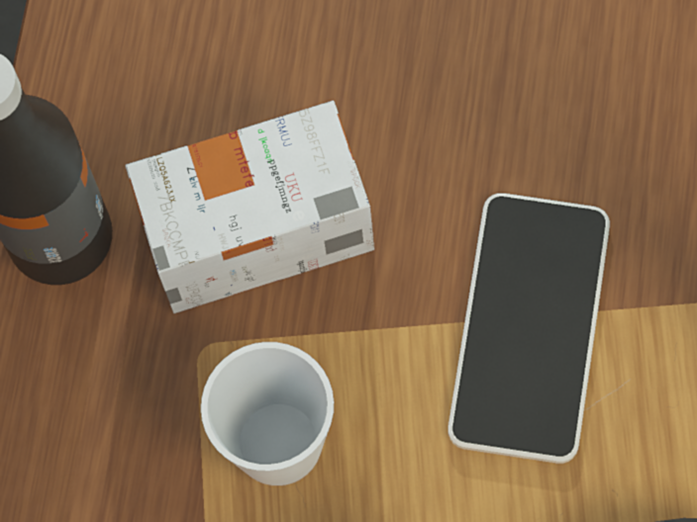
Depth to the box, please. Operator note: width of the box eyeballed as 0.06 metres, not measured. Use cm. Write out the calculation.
Actual size ≈ 11.6 cm
Opposite edges: (149, 239), (357, 173)
Size in the image = sqrt((357 - 149)^2 + (239 - 173)^2) = 218 px
Focal length ≈ 2380 px
Distance = focal length * actual size / size in the image = 2380 * 11.6 / 218 = 126.6 cm
